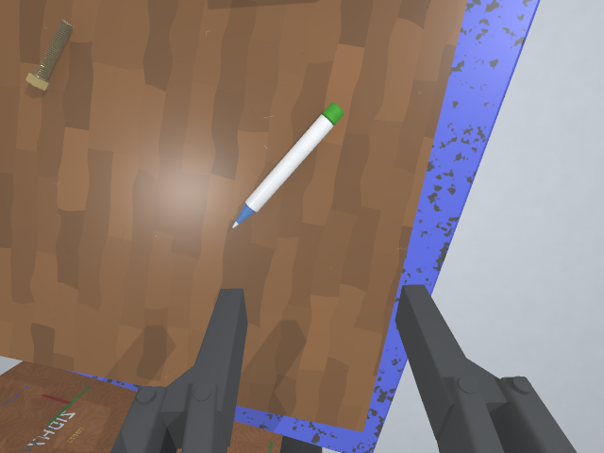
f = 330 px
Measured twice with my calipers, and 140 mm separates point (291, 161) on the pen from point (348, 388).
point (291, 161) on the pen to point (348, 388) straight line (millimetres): 140
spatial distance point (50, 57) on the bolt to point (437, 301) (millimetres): 1174
